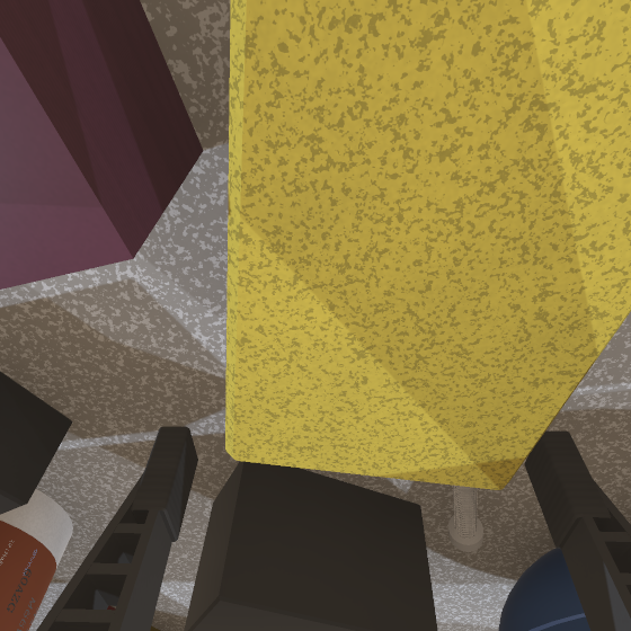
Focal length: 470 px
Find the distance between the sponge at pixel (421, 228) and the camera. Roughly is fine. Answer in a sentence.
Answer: The sponge at pixel (421, 228) has a depth from the camera of 6 cm.
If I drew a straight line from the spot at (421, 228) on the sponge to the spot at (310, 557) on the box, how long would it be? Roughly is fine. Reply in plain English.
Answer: Straight-line distance, the spot at (421, 228) on the sponge to the spot at (310, 557) on the box: 12 cm.
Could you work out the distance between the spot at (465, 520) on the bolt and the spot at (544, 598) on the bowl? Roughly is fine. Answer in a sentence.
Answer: A string stretched from the spot at (465, 520) on the bolt to the spot at (544, 598) on the bowl would measure 4 cm.
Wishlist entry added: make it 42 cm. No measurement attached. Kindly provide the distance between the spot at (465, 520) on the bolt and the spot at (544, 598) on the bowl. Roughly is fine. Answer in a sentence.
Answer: Taking depth into account, the spot at (465, 520) on the bolt and the spot at (544, 598) on the bowl are 4 cm apart.
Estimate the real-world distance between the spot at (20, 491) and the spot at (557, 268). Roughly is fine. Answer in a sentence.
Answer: Taking depth into account, the spot at (20, 491) and the spot at (557, 268) are 14 cm apart.
